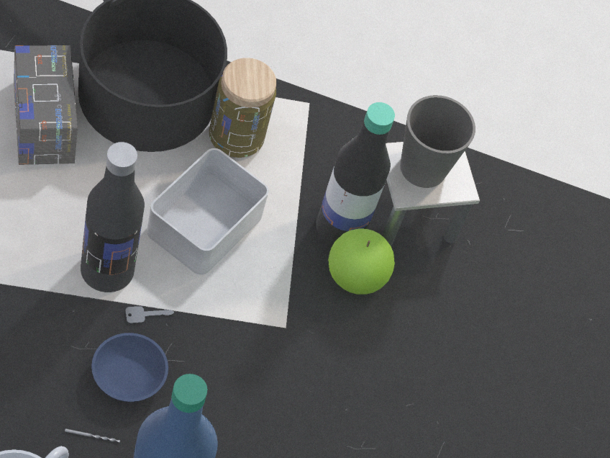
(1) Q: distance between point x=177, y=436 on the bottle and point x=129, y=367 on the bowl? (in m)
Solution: about 0.3 metres
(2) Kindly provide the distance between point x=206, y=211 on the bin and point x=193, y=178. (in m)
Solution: about 0.04 metres
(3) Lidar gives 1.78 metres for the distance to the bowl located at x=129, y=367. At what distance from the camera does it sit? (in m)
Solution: 1.78 metres
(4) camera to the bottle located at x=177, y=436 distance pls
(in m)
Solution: about 1.5 metres
